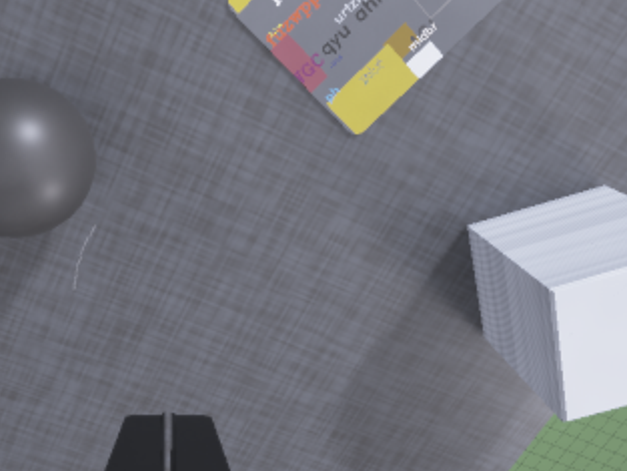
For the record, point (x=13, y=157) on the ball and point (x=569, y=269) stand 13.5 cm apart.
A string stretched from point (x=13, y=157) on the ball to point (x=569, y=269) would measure 13.5 cm.
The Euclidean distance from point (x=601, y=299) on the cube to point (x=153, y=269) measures 11.6 cm.
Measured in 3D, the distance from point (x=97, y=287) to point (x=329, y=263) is 7.1 cm.
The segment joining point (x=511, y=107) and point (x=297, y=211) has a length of 6.6 cm.
